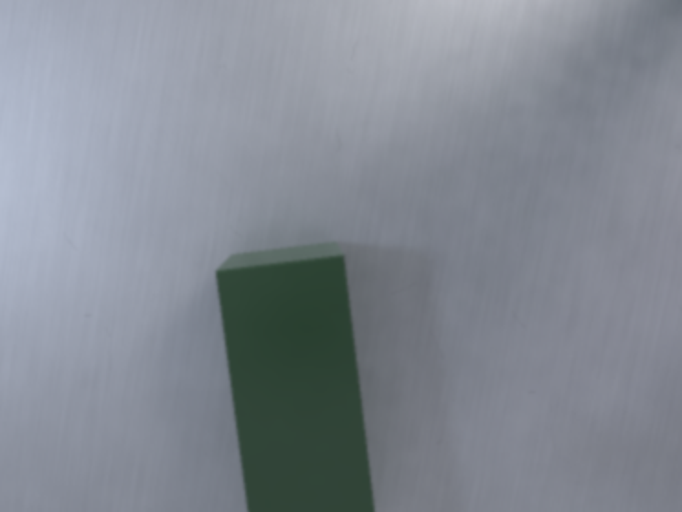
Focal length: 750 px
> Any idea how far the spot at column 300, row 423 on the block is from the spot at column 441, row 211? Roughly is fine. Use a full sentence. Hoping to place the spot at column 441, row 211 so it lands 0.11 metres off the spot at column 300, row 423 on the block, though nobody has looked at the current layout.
The direct distance between the spot at column 300, row 423 on the block and the spot at column 441, row 211 works out to 0.1 metres.
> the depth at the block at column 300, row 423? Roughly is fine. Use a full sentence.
Along the camera's viewing axis, the block at column 300, row 423 is 0.22 metres out.
